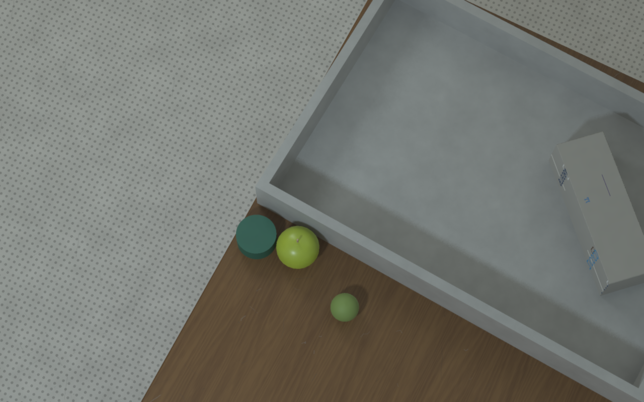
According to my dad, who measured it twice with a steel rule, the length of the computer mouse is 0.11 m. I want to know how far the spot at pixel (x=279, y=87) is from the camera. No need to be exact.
About 2.7 m.

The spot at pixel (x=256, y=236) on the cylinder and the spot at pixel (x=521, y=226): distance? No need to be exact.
About 0.4 m.

